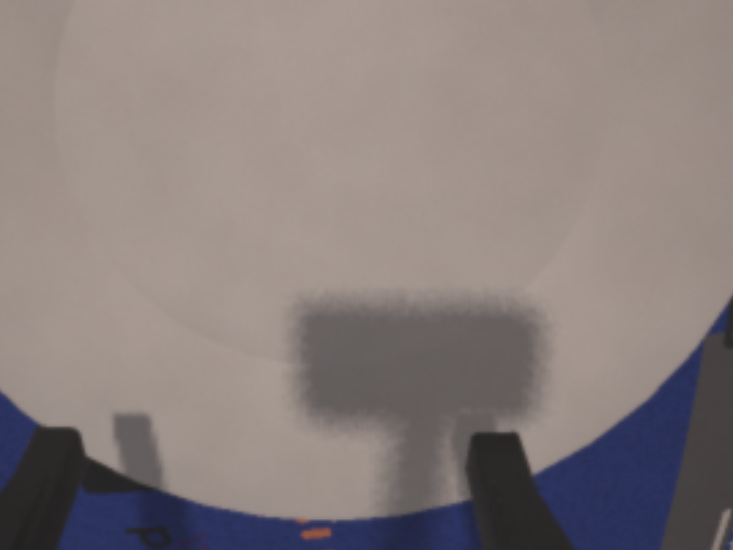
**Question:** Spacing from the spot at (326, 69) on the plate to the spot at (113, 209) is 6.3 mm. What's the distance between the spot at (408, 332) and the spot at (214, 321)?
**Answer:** ~5.2 cm.

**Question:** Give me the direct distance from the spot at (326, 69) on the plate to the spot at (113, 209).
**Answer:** I think there's been a mix-up: it looks like 6.3 cm, not 6.3 mm.

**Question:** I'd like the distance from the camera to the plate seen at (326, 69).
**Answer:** ~15.4 cm.

